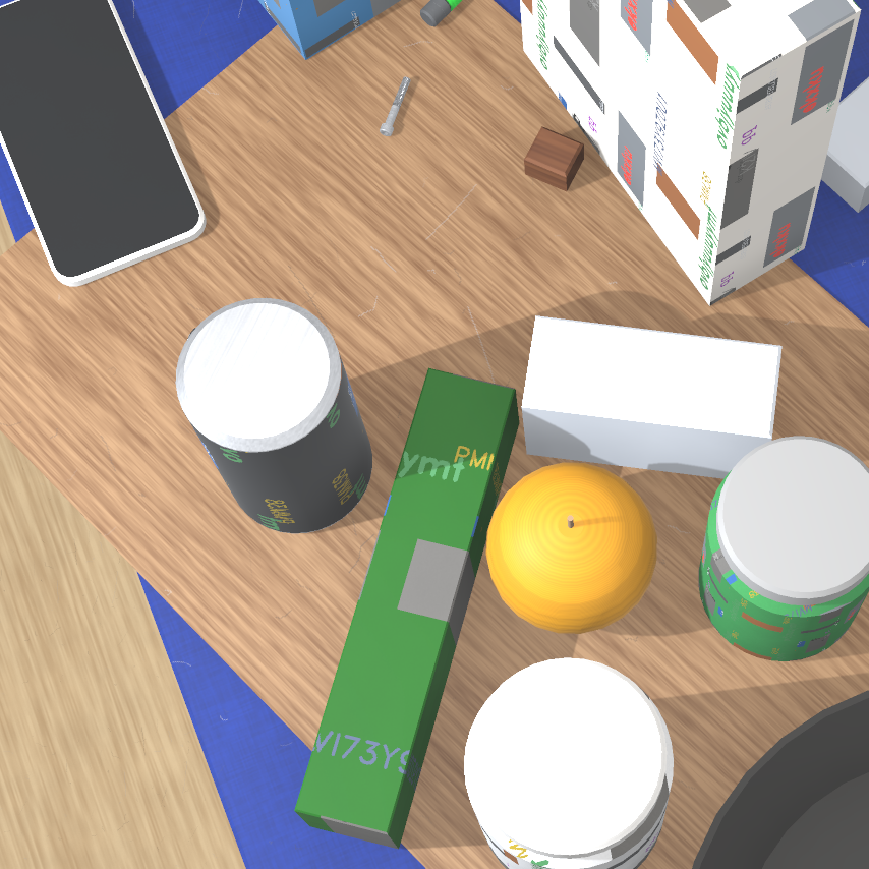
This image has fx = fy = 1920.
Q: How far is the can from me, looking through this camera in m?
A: around 0.76 meters
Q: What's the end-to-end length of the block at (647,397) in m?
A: around 0.107 meters
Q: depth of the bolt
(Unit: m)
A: around 0.938 meters
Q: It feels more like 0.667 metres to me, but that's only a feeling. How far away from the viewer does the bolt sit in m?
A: around 0.938 meters
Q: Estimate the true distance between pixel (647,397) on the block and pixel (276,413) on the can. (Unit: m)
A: around 0.161 meters
